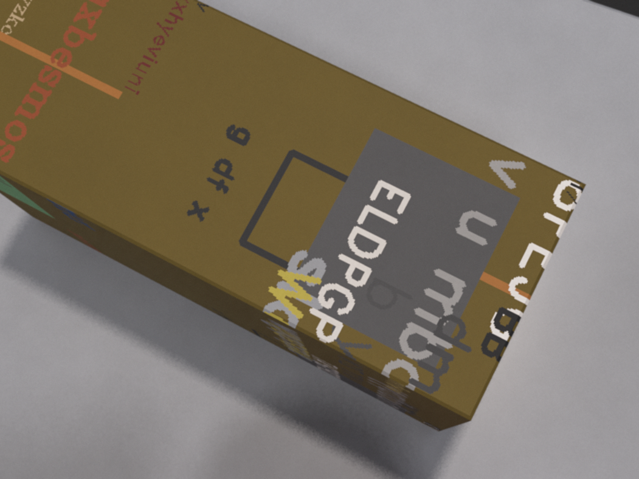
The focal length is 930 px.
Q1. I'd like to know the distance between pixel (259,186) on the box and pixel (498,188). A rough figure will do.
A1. 6 cm

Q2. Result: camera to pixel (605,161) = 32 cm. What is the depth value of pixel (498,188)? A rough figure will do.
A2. 22 cm

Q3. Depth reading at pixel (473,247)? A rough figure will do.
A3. 22 cm

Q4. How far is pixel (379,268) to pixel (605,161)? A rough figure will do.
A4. 14 cm

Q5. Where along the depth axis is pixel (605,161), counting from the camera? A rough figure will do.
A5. 32 cm

